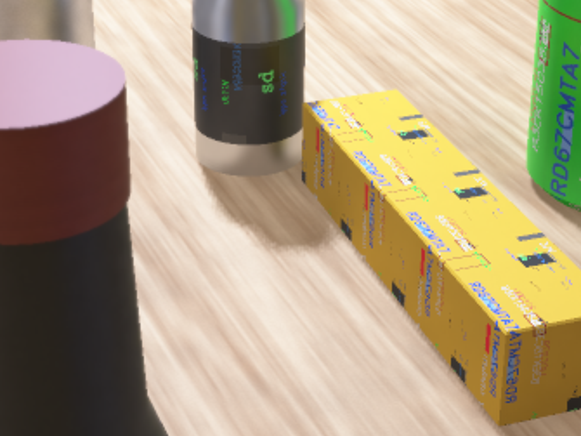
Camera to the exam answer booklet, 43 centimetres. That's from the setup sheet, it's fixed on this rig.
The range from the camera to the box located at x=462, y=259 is 57.1 centimetres.
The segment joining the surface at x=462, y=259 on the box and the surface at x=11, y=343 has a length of 36 centimetres.
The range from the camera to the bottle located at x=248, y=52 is 68.3 centimetres.
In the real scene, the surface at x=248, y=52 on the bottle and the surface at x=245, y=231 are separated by 7.6 centimetres, point to point.
